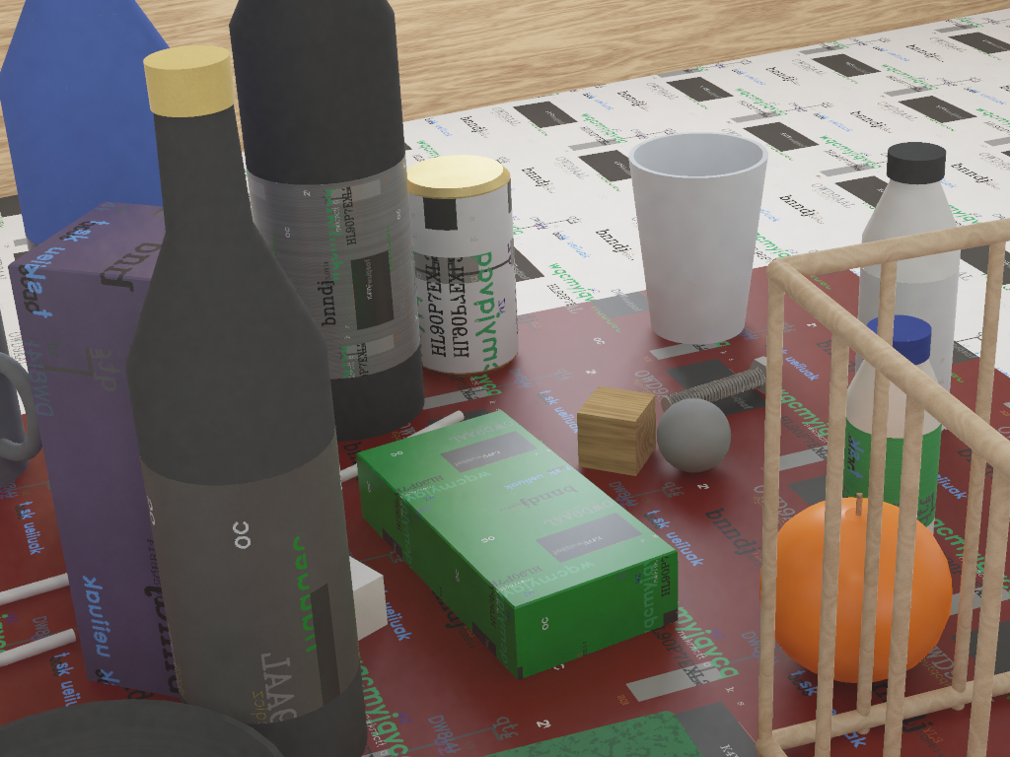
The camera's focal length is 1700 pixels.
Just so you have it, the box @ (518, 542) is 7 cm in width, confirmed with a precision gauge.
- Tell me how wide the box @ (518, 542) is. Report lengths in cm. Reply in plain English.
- The answer is 7 cm.
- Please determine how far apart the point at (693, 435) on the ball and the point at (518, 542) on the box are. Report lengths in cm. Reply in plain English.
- Straight line: 11 cm.
